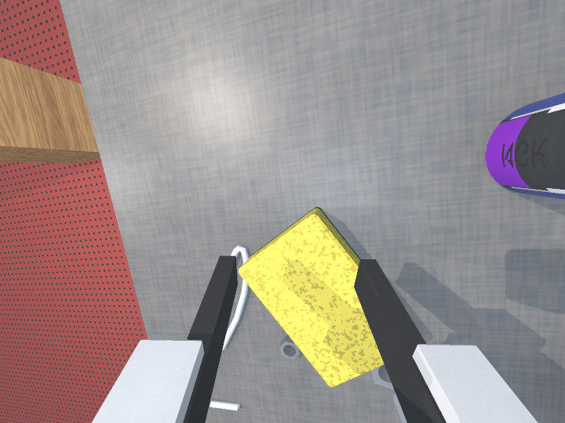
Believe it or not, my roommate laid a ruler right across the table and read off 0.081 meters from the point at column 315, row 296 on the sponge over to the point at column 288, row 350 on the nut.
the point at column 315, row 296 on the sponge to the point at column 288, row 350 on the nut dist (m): 0.081
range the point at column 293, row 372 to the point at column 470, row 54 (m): 0.269
